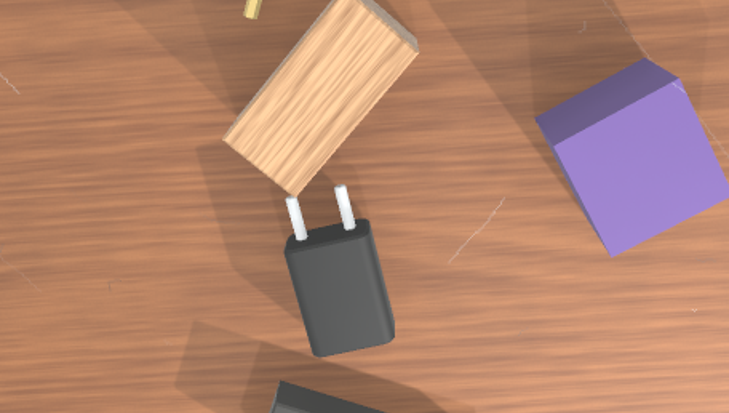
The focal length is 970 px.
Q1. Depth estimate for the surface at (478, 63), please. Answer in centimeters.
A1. around 36.4 cm

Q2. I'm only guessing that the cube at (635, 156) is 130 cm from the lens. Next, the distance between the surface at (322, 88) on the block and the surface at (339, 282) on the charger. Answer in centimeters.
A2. around 7.7 cm

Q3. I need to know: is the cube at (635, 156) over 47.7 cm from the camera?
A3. nope

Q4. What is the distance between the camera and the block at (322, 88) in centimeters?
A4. around 33 cm

